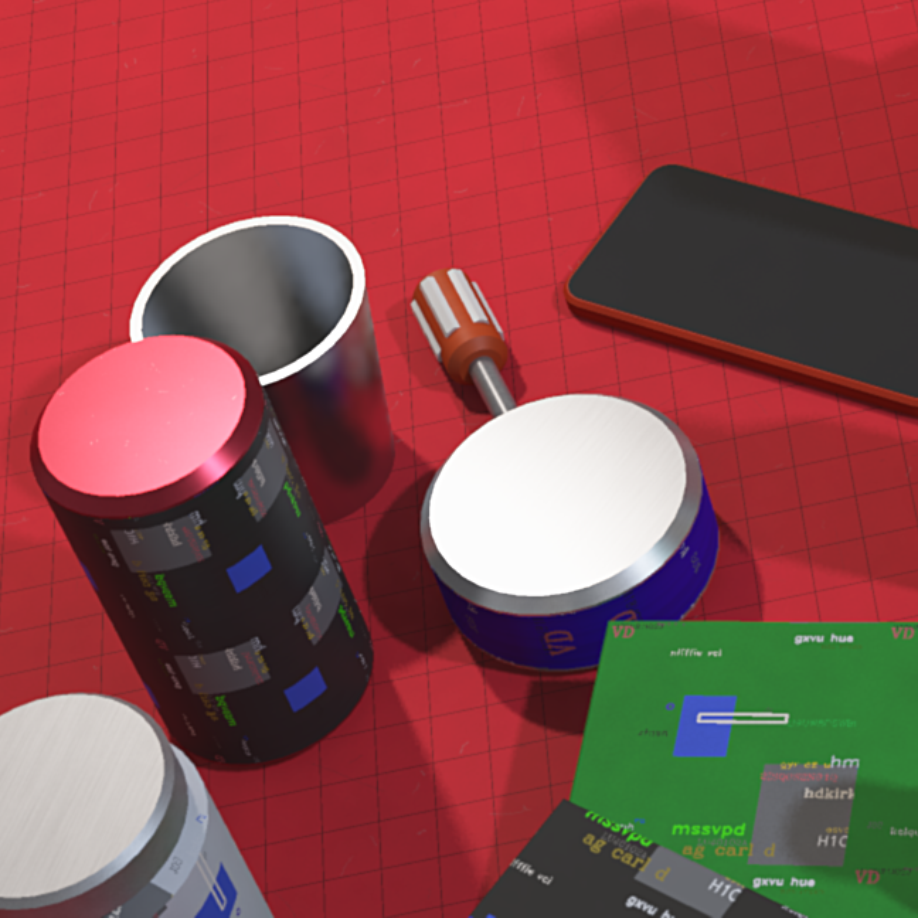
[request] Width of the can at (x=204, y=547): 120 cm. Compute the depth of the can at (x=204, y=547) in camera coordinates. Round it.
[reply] 89 cm.
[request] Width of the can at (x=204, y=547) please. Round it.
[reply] Roughly 6 cm. The 120 cm figure must have the wrong number or unit.
